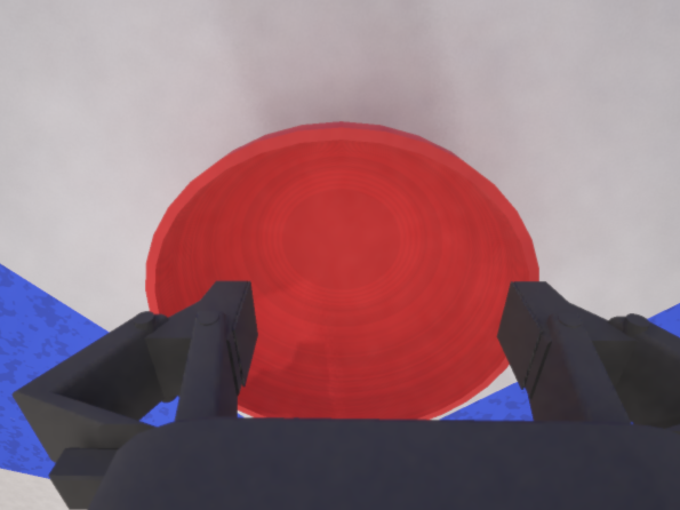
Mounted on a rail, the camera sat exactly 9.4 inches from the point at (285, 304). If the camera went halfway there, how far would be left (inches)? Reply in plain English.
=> It works out to 4.7 inches.
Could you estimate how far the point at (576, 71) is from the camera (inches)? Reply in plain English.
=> The distance between the lens and the point at (576, 71) is 7.1 inches.
